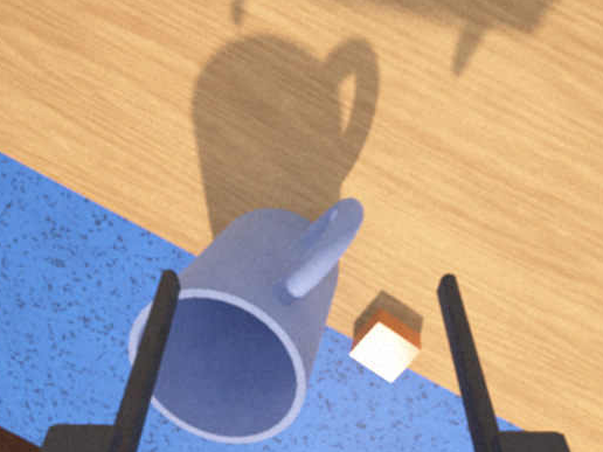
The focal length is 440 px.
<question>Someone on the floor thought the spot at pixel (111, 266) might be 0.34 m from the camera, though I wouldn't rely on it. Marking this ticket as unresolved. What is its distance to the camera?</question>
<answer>0.257 m.</answer>
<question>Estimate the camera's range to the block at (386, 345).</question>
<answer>0.219 m.</answer>
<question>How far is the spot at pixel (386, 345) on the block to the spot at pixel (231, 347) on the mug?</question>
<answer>0.076 m.</answer>
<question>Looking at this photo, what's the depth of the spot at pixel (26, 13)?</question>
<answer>0.21 m.</answer>
